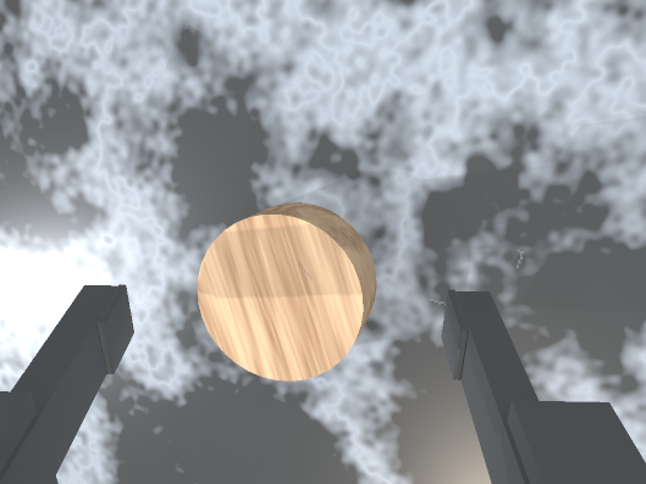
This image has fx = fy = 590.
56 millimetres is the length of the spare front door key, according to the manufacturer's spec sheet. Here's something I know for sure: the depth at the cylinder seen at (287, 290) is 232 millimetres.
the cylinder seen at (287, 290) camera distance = 232 millimetres
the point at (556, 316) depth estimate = 238 millimetres
